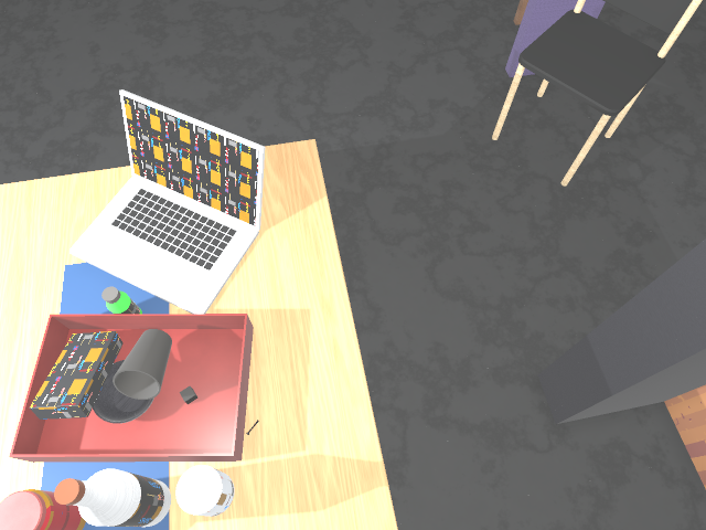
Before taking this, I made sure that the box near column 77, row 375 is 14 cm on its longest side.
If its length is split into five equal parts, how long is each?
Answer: 2.8 cm
